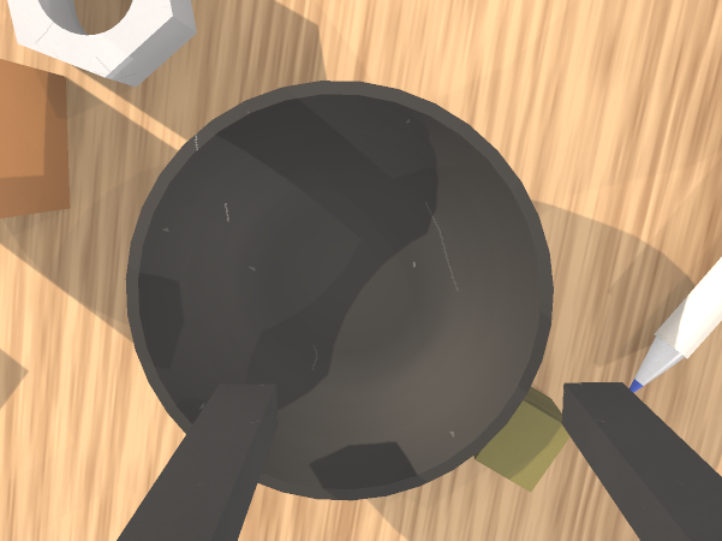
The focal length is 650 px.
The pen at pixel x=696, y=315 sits 17.1 centimeters from the camera.
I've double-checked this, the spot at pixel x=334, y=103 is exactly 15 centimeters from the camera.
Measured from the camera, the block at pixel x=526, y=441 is 16.4 centimeters away.
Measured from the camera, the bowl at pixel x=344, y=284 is 17.8 centimeters away.
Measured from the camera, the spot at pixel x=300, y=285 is 17.8 centimeters away.
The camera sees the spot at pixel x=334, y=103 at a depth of 15 centimeters.
